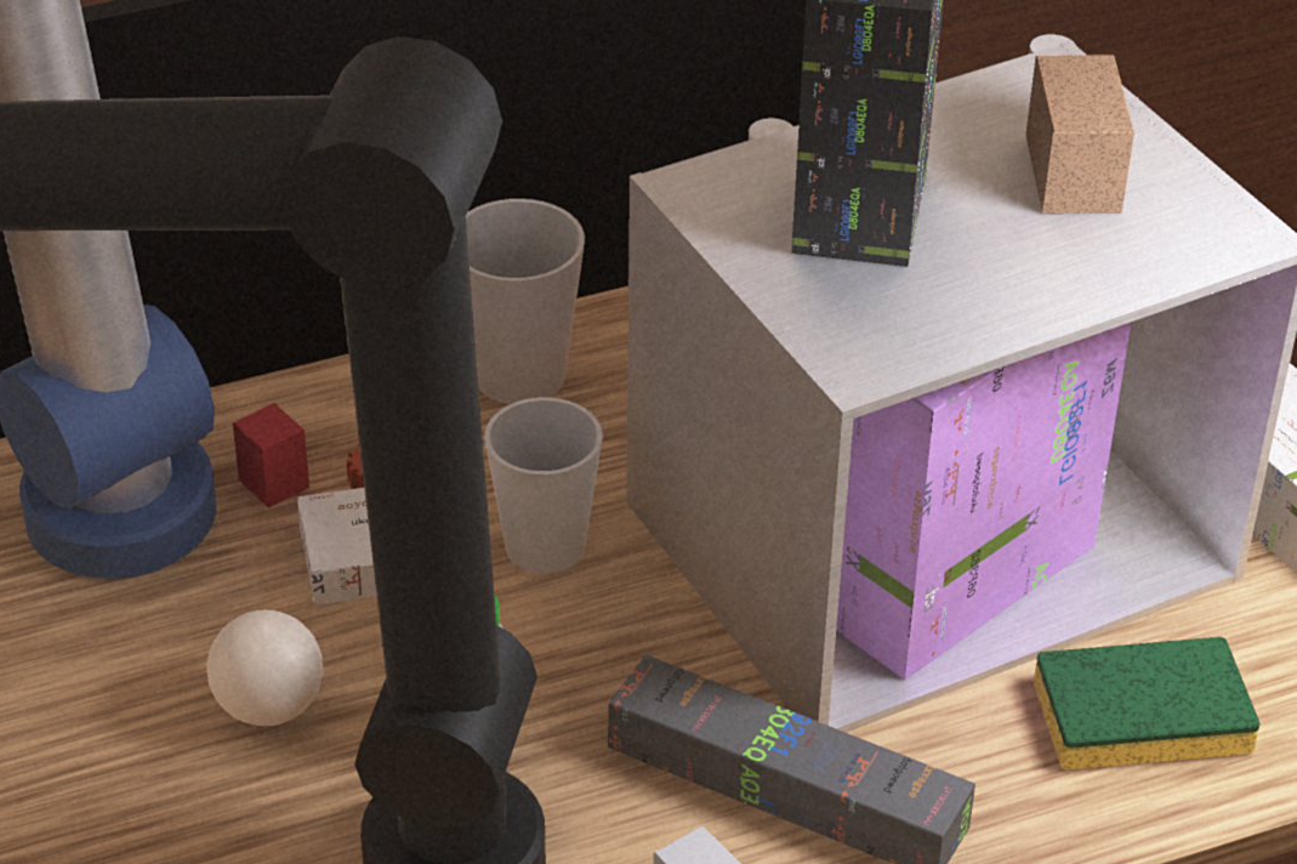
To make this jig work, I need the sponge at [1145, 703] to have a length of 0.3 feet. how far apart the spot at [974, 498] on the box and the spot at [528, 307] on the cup 1.1 feet
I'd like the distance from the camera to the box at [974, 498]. 5.2 feet
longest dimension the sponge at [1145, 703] 0.4 feet
